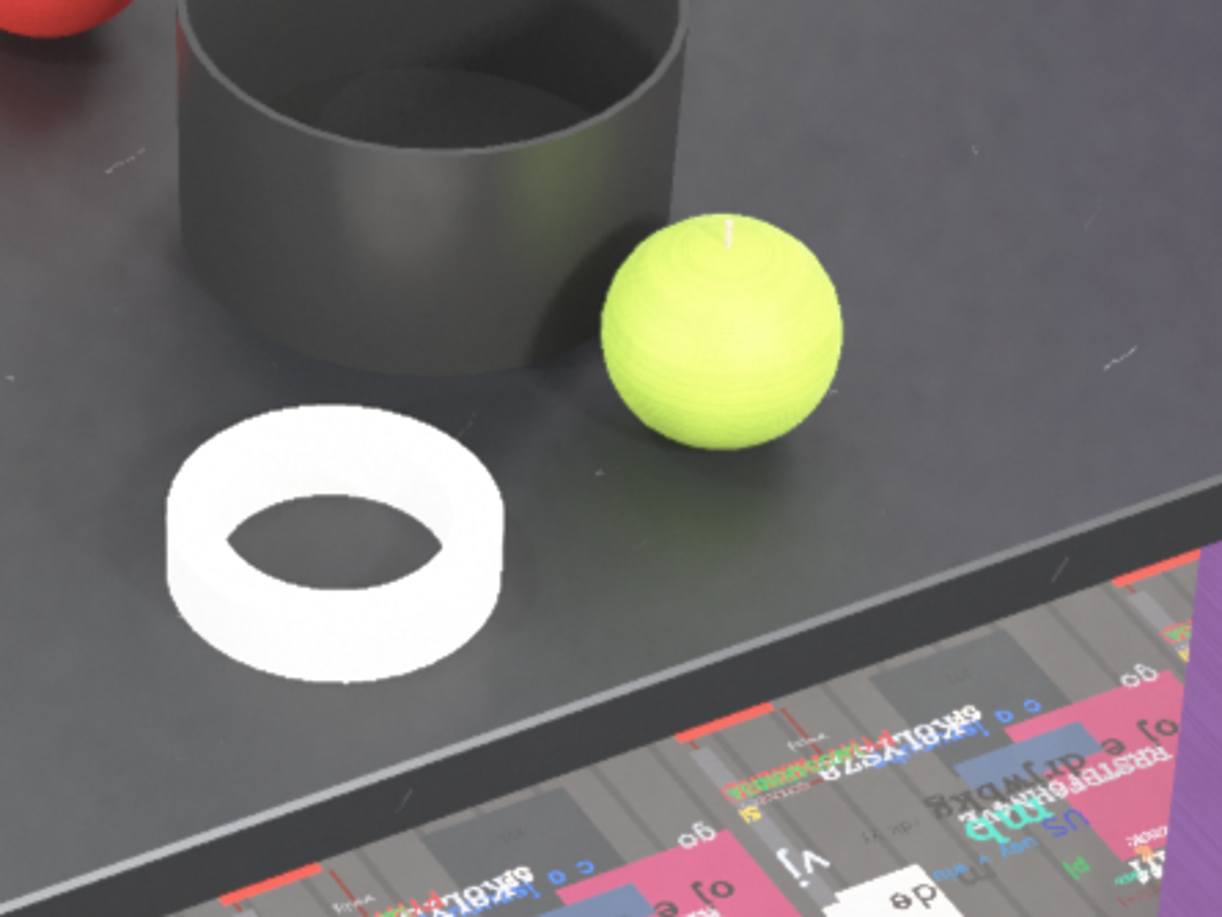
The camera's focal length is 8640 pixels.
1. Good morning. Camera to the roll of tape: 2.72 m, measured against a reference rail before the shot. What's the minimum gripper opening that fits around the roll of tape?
about 0.11 m
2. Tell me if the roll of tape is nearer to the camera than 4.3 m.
yes
